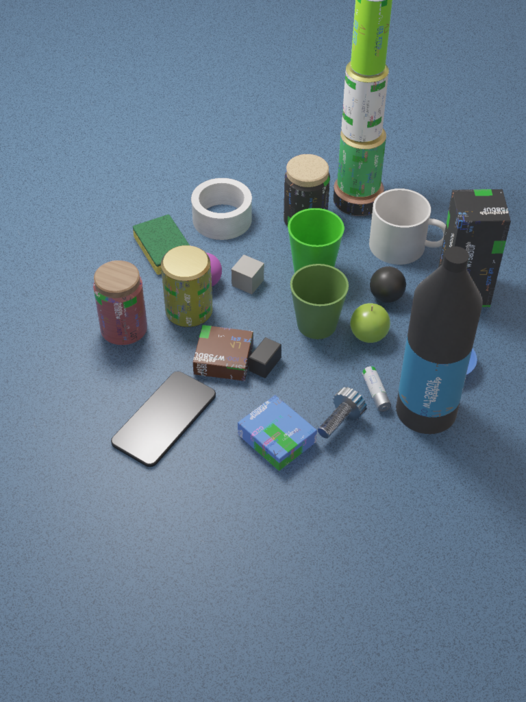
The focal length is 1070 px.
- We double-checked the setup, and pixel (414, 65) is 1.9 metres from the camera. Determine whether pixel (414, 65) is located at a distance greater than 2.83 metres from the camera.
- Nope.
